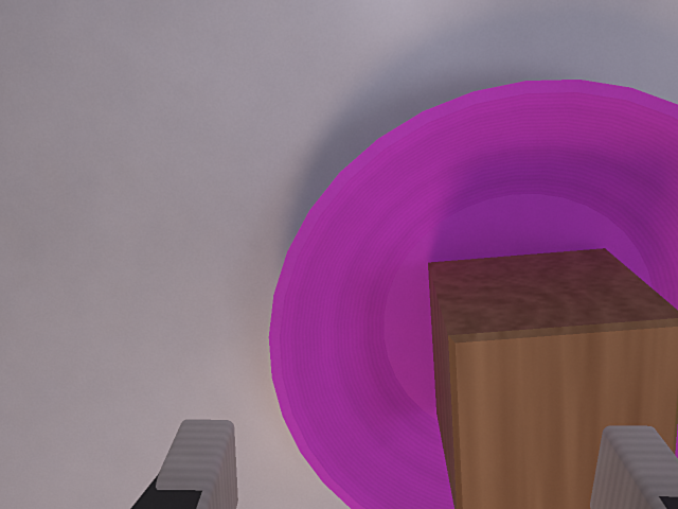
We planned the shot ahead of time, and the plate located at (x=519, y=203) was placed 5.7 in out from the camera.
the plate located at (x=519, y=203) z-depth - 5.7 in.
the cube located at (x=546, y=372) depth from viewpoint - 4.4 in.
